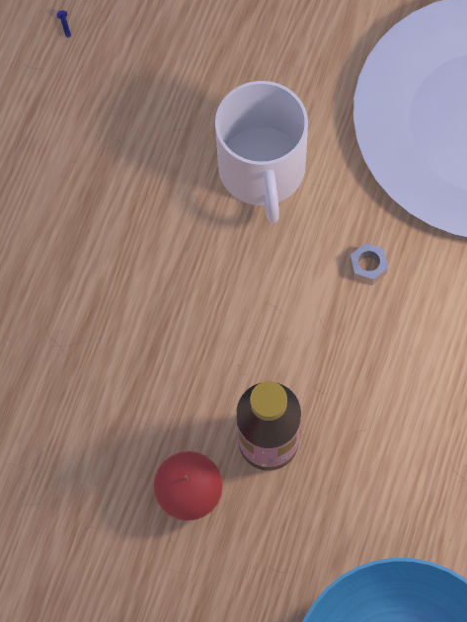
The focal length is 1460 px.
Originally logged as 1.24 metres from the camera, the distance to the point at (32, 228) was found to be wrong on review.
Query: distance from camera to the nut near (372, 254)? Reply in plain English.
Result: Estimated at 1.37 metres.
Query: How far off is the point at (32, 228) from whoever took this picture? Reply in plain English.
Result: It's roughly 1.39 metres from the lens.
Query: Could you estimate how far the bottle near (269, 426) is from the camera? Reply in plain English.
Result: Somewhere near 1.2 metres.
